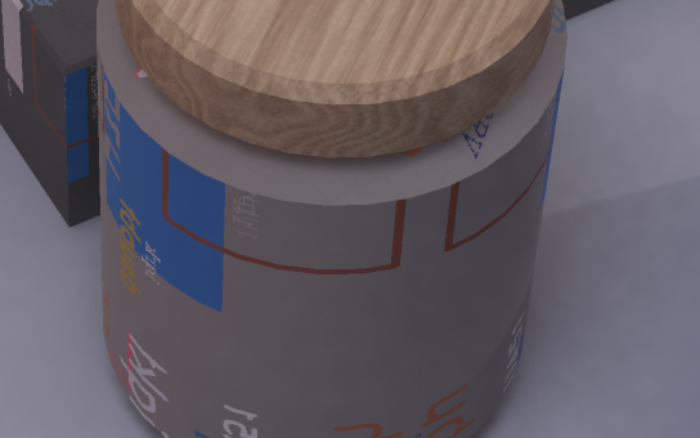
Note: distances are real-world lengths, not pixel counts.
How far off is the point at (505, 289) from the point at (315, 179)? about 2 in
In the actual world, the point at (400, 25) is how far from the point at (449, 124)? about 0.6 in
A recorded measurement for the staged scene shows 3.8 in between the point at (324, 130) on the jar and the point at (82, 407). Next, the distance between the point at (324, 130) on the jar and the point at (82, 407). 3.8 in
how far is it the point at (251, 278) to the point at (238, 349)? about 0.7 in
